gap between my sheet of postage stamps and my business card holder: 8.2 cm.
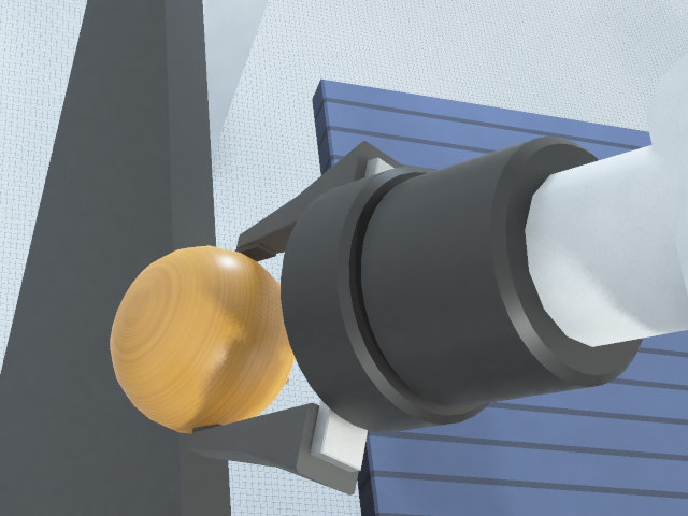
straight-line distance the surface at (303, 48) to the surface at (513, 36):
42.8 cm.
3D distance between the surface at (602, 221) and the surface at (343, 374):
9.9 cm.
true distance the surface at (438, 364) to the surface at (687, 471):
65.6 cm.
